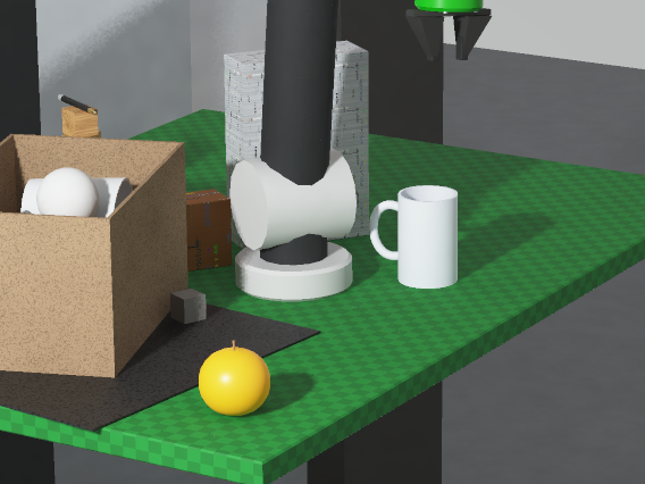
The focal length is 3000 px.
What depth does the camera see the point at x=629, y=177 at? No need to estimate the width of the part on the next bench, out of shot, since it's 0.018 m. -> 3.79 m
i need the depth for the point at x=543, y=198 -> 3.71 m
